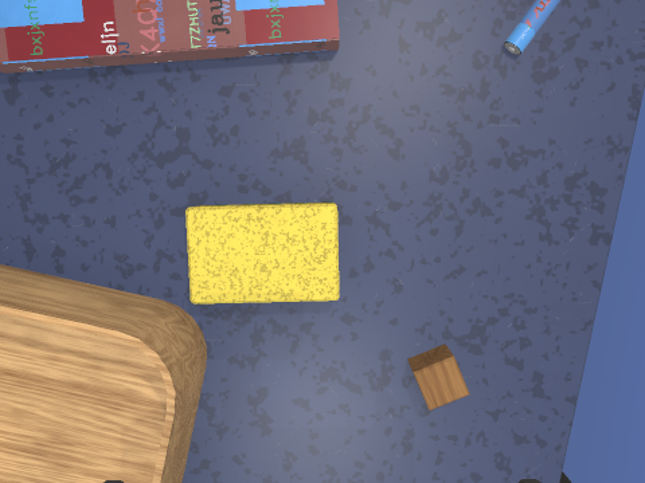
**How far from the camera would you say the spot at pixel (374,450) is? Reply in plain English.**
16.5 inches, roughly.

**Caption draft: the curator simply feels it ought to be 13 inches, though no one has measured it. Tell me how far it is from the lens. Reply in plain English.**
Roughly 16.5 inches.

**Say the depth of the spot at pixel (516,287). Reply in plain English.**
15.9 inches, roughly.

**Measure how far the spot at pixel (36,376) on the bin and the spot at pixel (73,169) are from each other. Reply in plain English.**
Roughly 6.4 inches.

